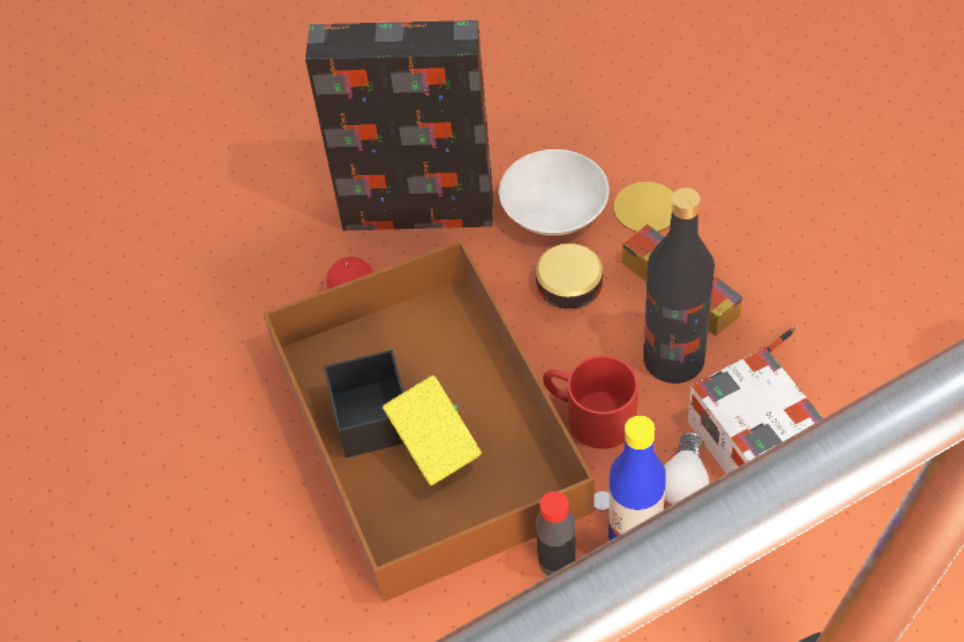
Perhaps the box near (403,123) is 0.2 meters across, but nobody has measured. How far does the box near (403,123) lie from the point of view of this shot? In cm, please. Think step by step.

Physical span ≈ 20.1 cm
Endpoints: (320, 128), (486, 122)
Span in the image = √((486 - 320)² + (128 - 122)²) = 166 px
Focal length ≈ 1470 px
Depth = focal length · physical span / span in the image = 1470 · 20.1 / 166 = 178.0 cm
